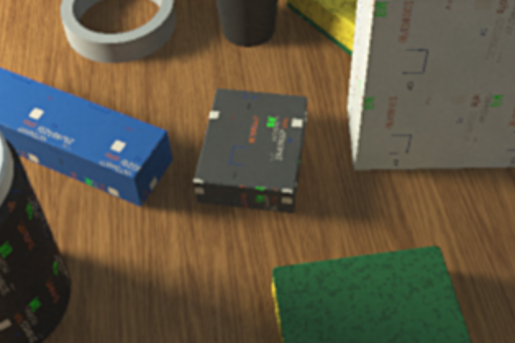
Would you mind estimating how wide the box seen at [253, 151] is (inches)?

I'd estimate 2.7 in.

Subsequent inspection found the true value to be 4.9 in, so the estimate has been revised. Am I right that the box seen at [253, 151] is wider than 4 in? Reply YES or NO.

YES.

